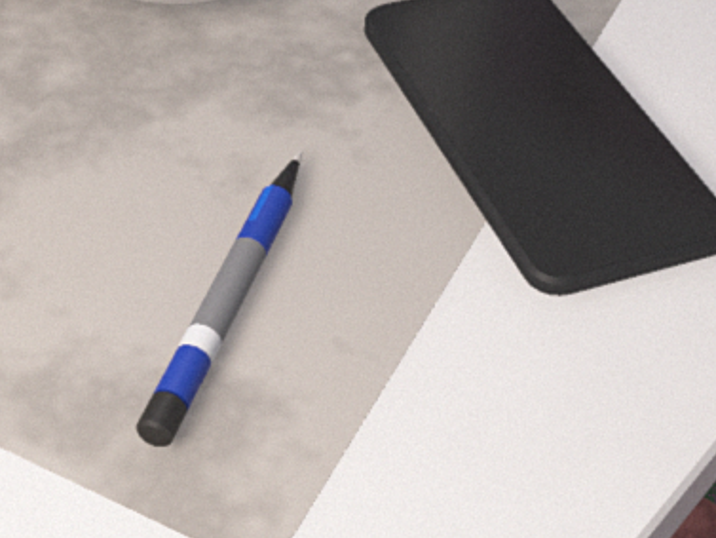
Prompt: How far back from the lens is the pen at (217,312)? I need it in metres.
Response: roughly 0.404 meters

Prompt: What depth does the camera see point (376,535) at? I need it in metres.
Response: roughly 0.368 meters

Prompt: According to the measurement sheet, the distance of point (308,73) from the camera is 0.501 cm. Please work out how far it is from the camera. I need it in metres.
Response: It looks closer to 0.501 meters, so I'd double-check that 0.501 cm.

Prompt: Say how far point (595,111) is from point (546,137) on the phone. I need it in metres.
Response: roughly 0.024 meters

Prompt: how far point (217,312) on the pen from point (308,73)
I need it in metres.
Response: roughly 0.13 meters

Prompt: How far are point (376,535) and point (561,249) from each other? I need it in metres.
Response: roughly 0.115 meters

